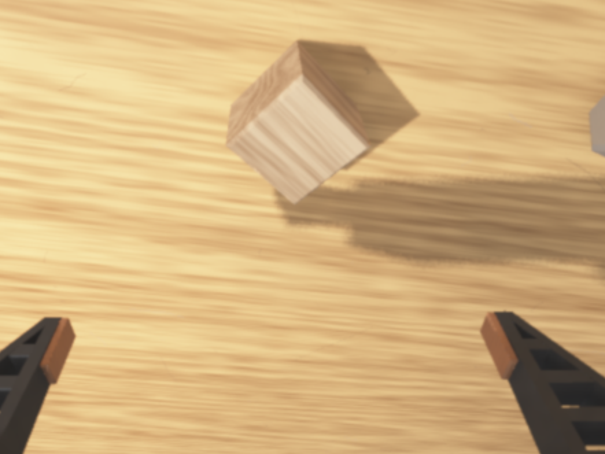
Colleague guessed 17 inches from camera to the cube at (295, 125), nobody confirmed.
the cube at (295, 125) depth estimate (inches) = 6.1
